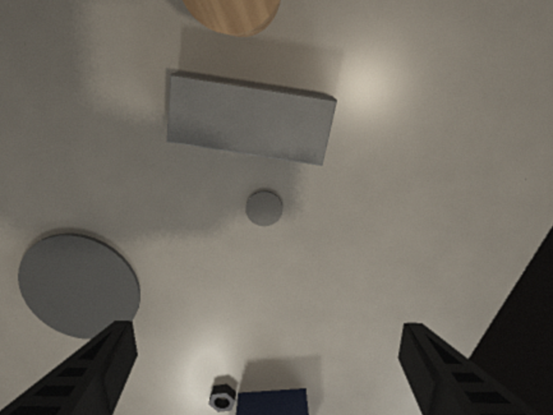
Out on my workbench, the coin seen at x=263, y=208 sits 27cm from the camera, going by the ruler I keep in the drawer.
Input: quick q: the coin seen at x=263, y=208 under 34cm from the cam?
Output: yes
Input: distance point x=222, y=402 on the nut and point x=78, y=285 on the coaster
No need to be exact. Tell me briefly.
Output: Straight line: 15cm.
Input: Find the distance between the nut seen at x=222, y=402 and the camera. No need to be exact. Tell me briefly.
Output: 33cm from the camera.
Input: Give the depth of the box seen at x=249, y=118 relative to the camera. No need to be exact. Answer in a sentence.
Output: The camera is 23cm from the box seen at x=249, y=118.
